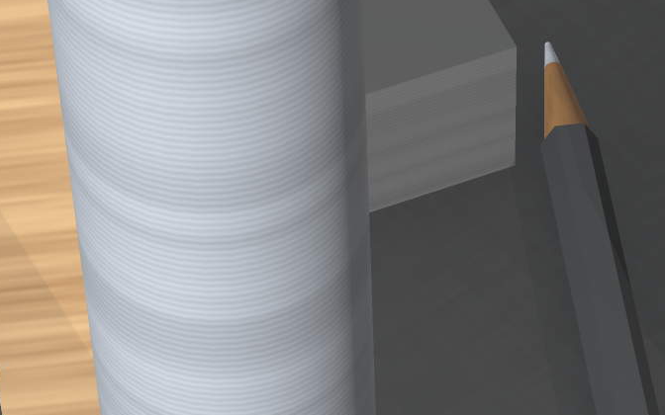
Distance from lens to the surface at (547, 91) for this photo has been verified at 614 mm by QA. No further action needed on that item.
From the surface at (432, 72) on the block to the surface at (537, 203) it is 34 mm.
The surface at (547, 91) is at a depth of 614 mm.
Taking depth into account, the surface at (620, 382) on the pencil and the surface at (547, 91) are 65 mm apart.
